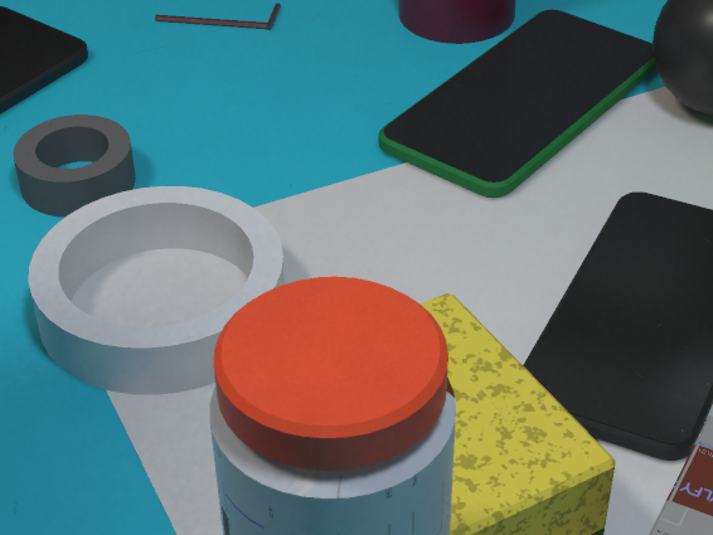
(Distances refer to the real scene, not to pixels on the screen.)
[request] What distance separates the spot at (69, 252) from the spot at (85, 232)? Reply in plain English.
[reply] roughly 1.1 centimetres
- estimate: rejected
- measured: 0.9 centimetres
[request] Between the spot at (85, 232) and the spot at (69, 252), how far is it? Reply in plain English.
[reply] No need to estimate: it's 0.9 centimetres.
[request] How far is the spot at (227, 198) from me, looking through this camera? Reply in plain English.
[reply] That's 46.5 centimetres.
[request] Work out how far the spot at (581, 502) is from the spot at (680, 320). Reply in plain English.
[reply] I get 9.7 centimetres.
